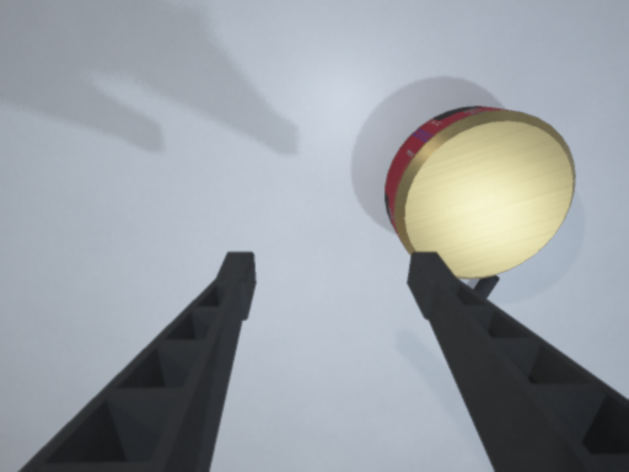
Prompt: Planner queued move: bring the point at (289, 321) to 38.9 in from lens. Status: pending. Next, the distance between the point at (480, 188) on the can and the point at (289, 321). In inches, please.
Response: 5.7 in.

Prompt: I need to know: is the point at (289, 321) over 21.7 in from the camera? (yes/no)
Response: No.

